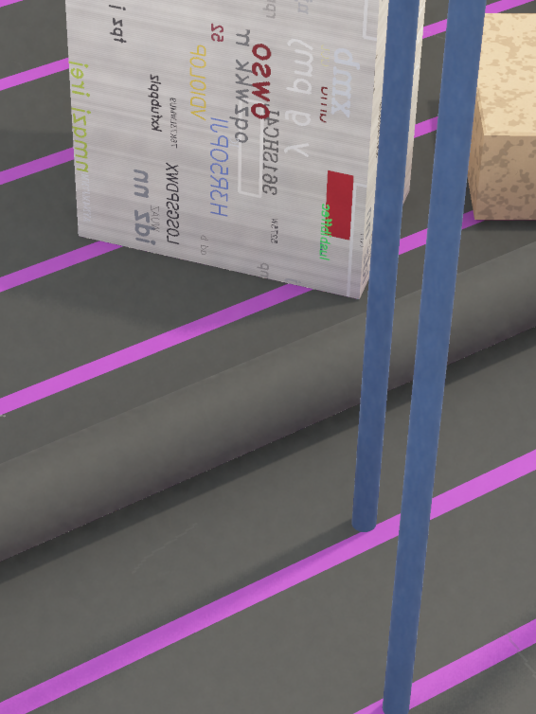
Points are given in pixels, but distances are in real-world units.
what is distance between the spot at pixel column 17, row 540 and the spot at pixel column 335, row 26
I'd say 6.8 in.
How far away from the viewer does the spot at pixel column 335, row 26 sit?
Estimated at 22 in.
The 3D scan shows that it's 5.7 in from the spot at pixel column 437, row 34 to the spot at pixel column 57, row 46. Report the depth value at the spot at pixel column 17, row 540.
20.6 in.
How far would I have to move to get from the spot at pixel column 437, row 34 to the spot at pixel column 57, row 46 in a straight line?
It comes to 5.7 in.
